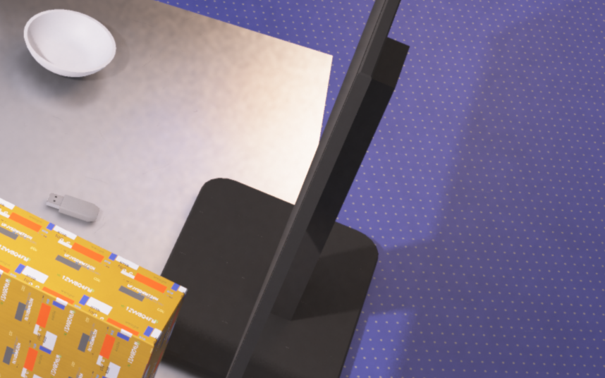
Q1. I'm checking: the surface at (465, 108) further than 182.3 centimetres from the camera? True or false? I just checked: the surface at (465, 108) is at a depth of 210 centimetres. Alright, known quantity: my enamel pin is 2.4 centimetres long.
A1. true

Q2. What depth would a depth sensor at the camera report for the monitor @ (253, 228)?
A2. 182.3 centimetres

